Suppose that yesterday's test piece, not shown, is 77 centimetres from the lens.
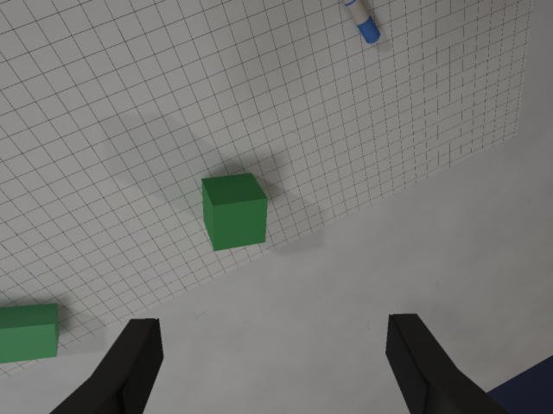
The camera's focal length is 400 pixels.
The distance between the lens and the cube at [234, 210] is 21.4 centimetres.
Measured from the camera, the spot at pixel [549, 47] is 27 centimetres away.
